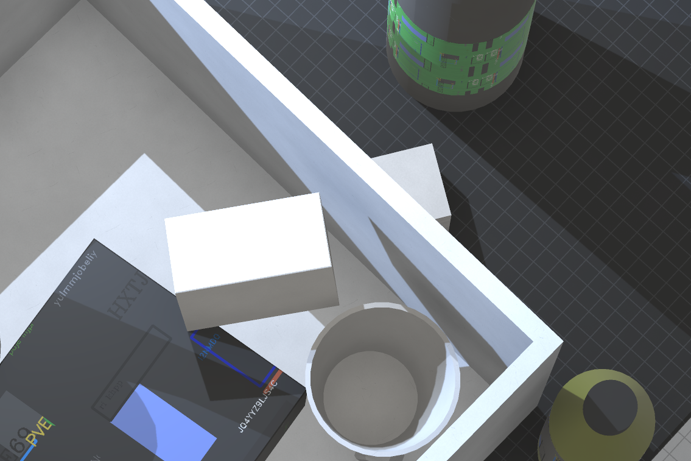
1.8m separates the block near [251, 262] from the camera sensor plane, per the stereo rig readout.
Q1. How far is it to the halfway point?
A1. 0.9m

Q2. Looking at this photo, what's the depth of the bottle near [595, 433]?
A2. 1.8m

